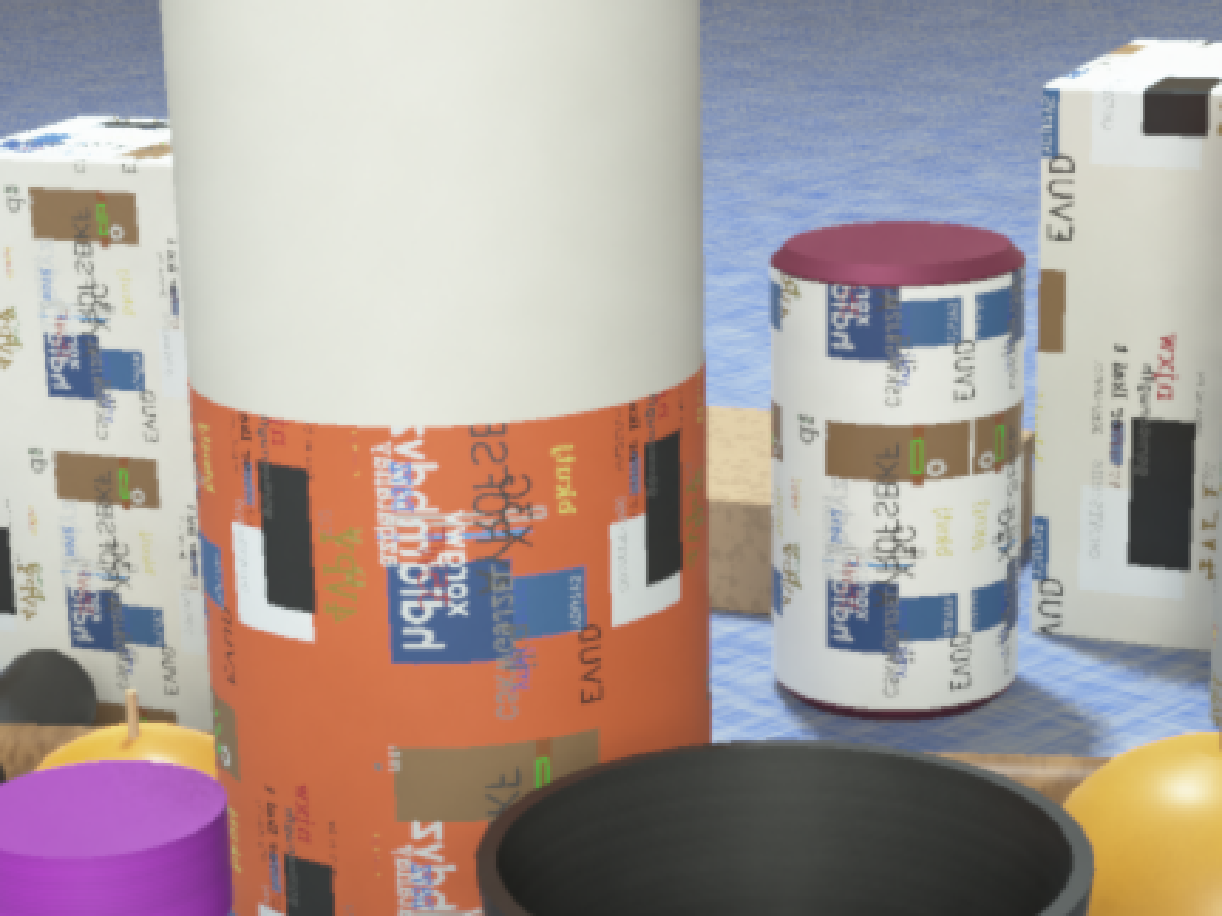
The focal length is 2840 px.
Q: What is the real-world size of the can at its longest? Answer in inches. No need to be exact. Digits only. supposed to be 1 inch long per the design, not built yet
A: 5
